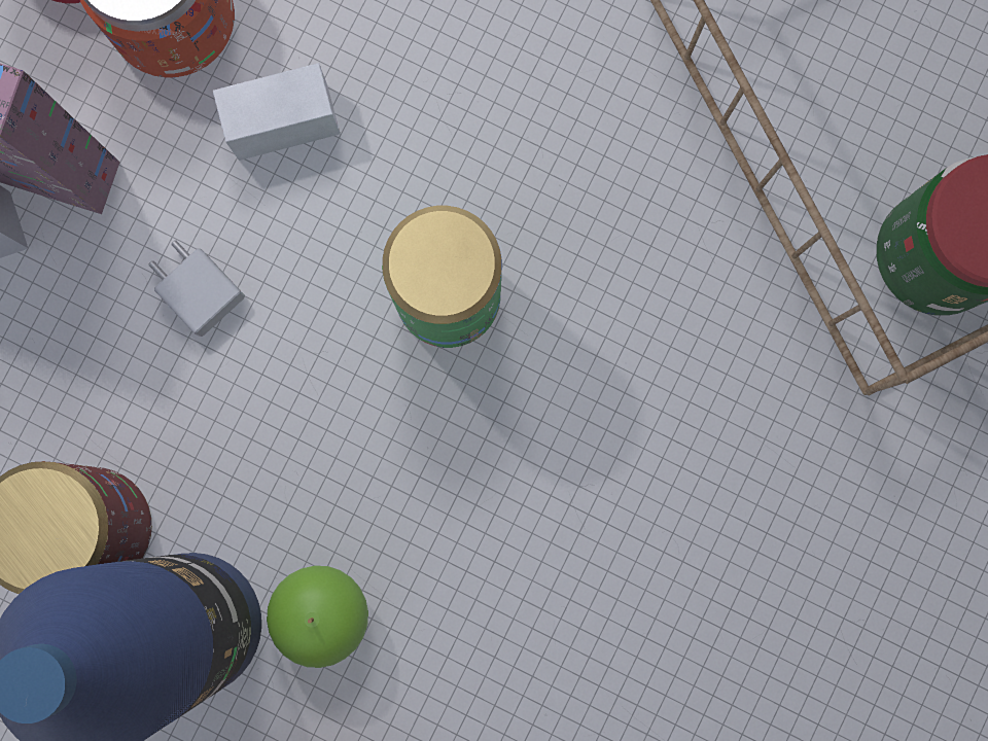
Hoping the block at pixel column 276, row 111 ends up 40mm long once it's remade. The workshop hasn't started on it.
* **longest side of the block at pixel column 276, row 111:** 69mm
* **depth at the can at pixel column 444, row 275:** 776mm
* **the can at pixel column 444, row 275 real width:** 64mm
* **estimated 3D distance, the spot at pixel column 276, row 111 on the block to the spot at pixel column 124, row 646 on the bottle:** 371mm
